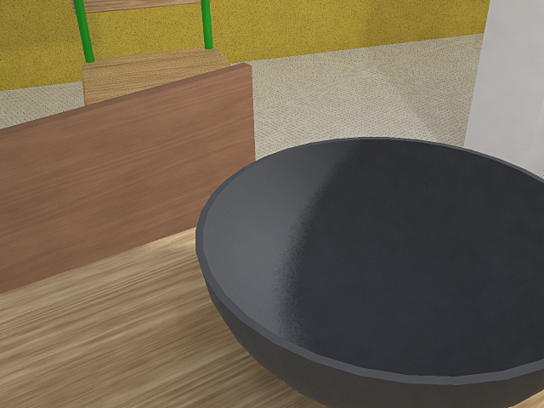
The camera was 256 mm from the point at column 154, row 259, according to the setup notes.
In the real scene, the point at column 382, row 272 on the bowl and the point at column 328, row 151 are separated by 56 mm, point to point.
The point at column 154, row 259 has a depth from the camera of 256 mm.
